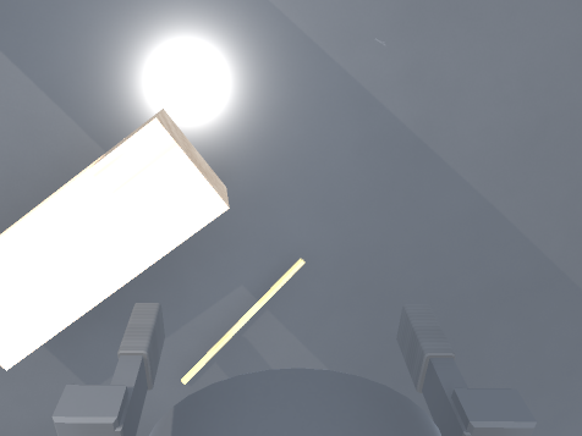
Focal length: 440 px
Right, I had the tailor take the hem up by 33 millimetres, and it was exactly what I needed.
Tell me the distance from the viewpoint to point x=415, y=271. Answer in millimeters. 207 millimetres
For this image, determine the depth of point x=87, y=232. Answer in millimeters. 147 millimetres
